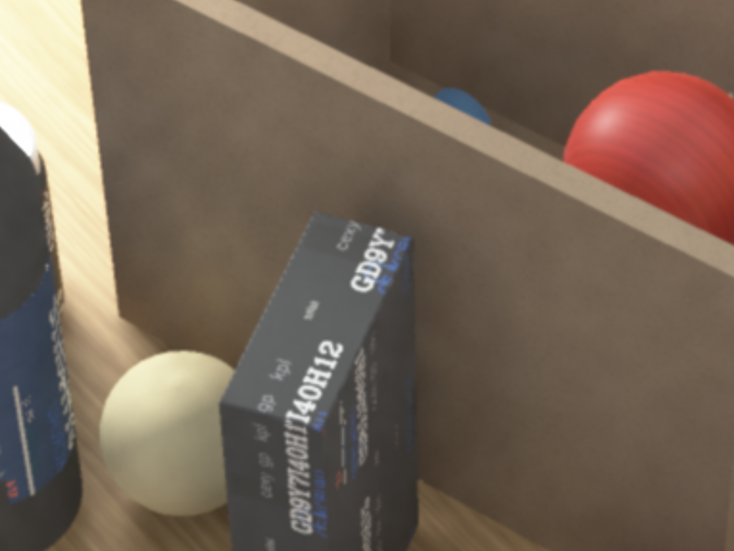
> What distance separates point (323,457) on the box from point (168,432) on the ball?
0.15 m
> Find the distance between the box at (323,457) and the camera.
1.21 m
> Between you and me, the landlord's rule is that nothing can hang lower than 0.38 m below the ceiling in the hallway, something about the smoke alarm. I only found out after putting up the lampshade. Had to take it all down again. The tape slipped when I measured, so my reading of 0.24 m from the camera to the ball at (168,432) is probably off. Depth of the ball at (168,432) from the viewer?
1.35 m
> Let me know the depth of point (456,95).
1.5 m
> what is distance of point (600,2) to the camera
1.44 m
